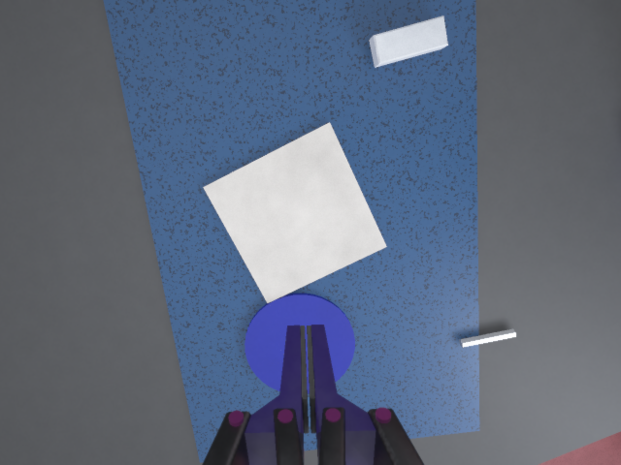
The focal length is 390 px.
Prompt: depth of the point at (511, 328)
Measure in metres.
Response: About 0.34 meters.

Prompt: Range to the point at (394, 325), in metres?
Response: About 0.33 meters.

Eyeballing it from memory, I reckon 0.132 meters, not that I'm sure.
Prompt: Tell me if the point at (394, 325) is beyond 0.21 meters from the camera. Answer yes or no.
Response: Yes.

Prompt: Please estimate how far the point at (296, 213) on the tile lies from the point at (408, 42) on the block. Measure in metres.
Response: About 0.141 meters.

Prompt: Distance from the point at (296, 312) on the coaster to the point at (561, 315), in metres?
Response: About 0.222 meters.

